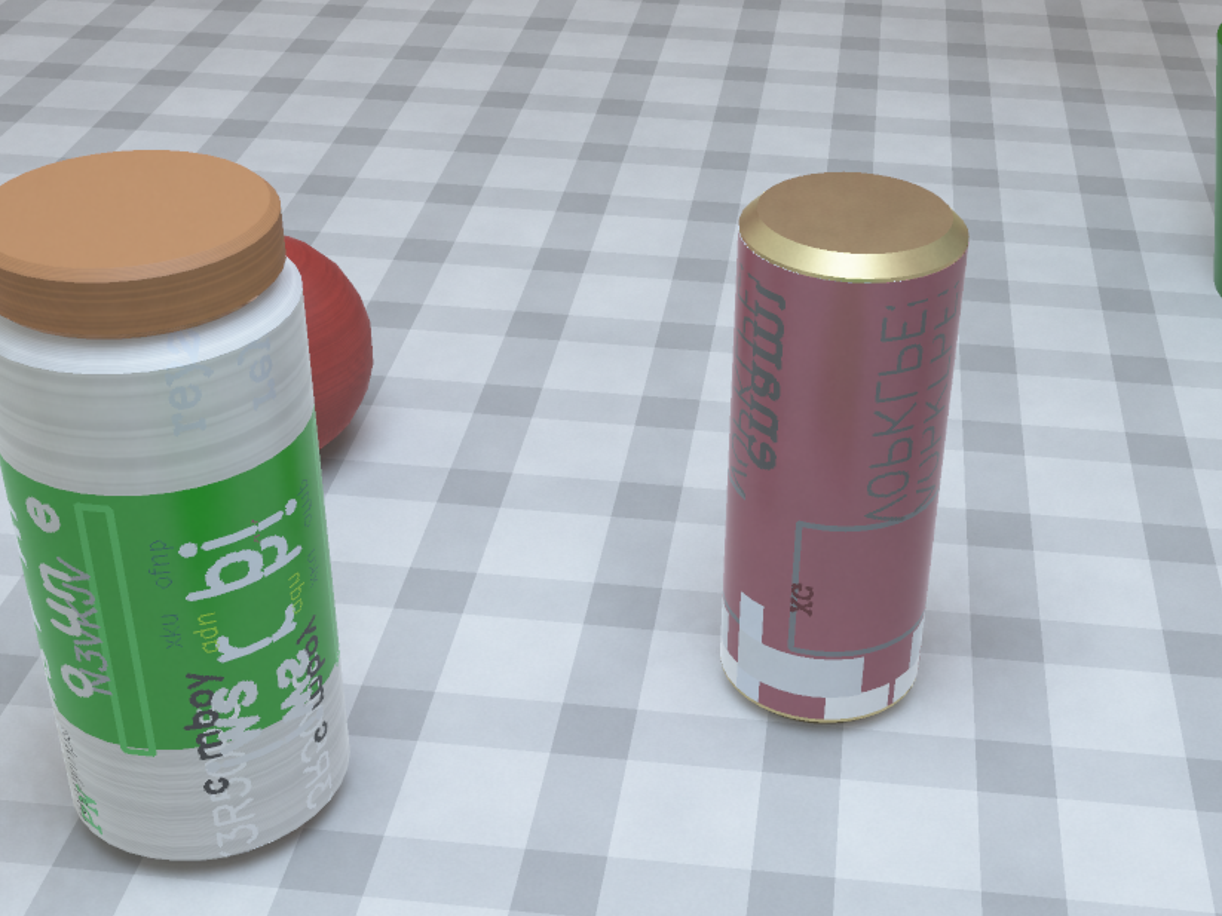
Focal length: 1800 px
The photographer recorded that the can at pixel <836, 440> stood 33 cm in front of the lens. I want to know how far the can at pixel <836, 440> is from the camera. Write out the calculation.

Depth ≈ 33.0 cm (your figure)
Answer: 33.0 cm
